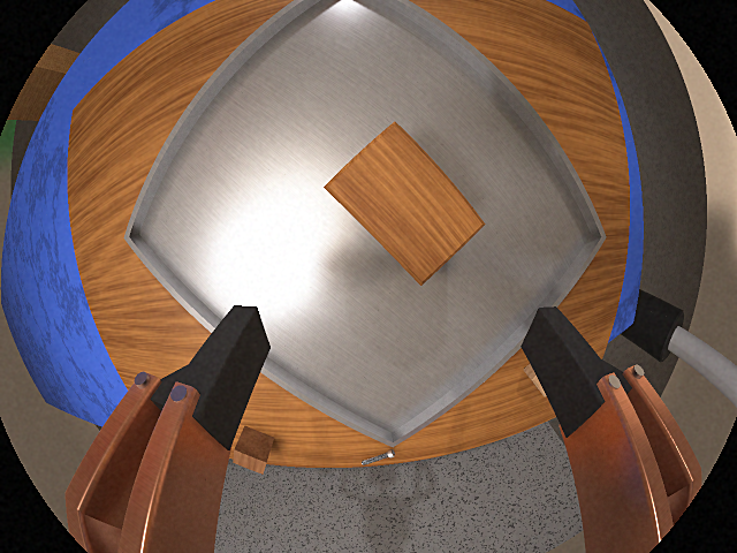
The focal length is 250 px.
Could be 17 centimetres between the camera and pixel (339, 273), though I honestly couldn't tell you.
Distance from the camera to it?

The range from the camera to pixel (339, 273) is 12.4 centimetres.

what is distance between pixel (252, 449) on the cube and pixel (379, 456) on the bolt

Measured point to point, pixel (252, 449) on the cube and pixel (379, 456) on the bolt are 10.6 centimetres apart.

